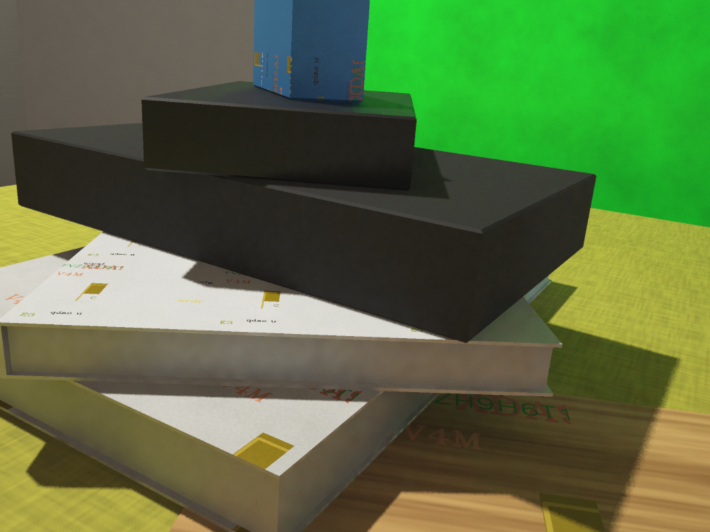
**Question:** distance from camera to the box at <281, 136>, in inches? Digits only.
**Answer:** 7.6

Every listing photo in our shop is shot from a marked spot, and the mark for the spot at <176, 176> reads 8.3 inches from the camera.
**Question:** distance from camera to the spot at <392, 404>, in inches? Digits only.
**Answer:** 7.3

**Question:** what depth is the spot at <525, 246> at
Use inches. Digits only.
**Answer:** 7.5

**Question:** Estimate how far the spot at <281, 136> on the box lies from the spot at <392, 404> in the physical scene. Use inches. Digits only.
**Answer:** 3.4

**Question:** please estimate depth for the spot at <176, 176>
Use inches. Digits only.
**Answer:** 8.3

